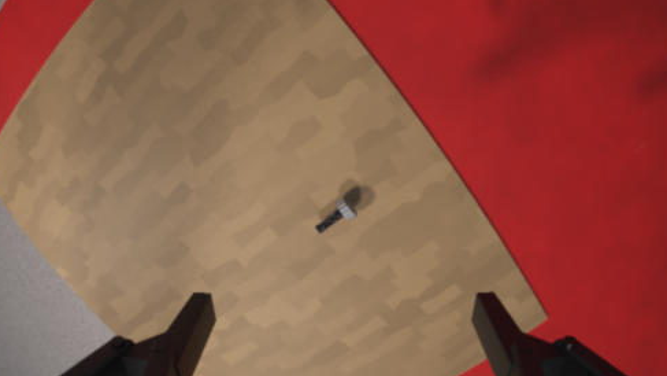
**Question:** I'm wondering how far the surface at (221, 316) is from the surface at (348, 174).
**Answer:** 14 cm

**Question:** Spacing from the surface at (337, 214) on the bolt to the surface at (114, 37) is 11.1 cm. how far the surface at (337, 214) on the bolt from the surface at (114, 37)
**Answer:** 11.1 cm

